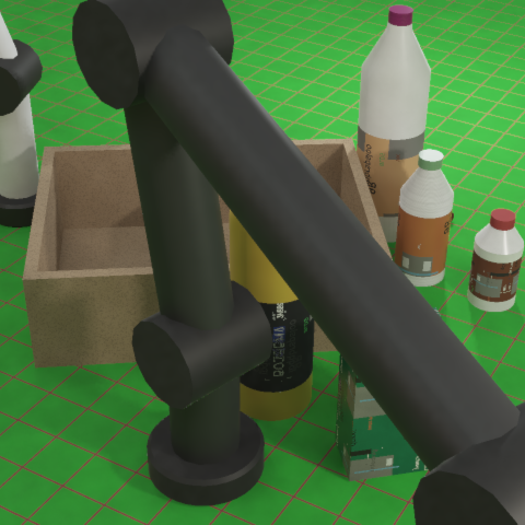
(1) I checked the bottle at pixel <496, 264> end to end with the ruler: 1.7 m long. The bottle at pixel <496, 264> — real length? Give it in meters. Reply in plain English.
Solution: Roughly 0.13 m. The 1.7 m figure must have the wrong number or unit.
